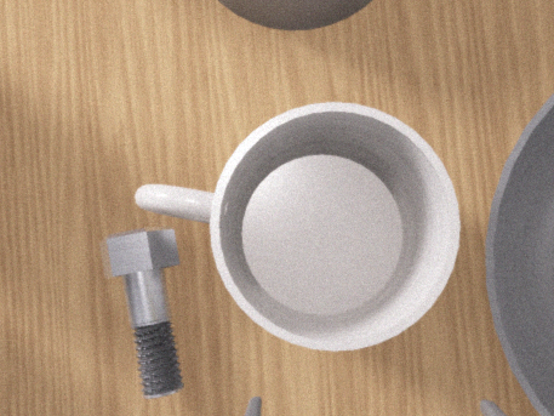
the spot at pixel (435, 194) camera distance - 0.195 meters
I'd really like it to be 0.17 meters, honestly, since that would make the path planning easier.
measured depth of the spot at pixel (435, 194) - 0.195 meters
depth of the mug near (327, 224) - 0.265 meters
